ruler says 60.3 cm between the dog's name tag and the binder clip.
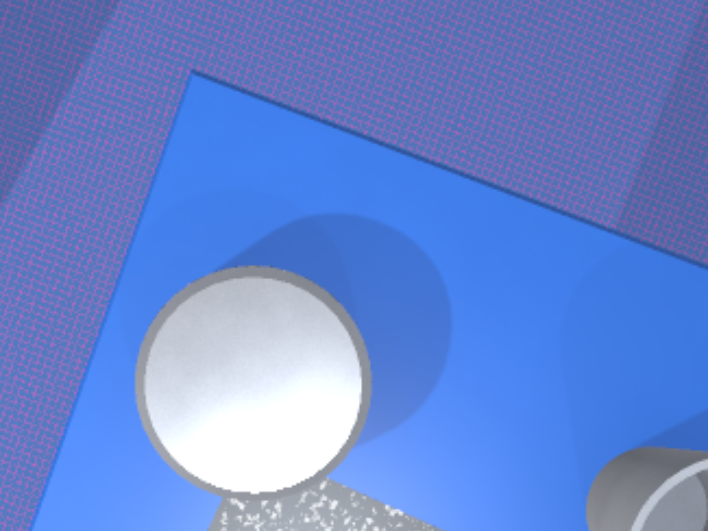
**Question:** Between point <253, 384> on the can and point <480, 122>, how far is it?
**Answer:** 79.7 cm.

